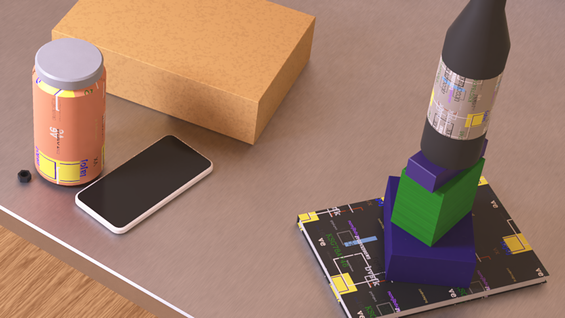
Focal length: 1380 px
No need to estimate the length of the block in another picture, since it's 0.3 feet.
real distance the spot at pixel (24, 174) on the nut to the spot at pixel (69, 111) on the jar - 0.4 feet
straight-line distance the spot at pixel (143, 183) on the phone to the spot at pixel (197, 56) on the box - 0.6 feet
